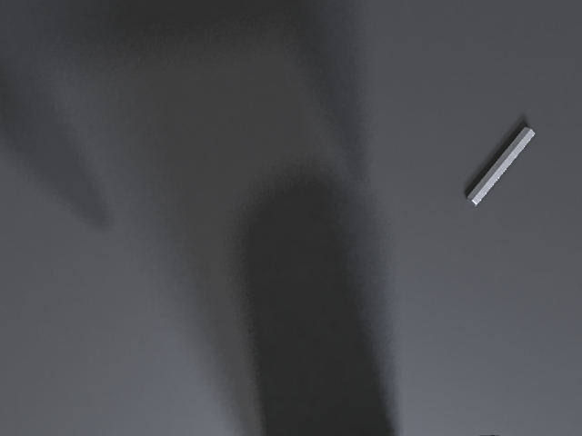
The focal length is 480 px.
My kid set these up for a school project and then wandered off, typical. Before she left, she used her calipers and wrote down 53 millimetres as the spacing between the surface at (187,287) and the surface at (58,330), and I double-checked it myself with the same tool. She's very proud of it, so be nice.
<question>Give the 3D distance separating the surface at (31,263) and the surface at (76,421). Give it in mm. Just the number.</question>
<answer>68</answer>
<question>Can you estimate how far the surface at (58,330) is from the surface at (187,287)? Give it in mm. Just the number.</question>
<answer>53</answer>
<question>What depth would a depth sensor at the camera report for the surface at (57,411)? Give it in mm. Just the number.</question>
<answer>195</answer>
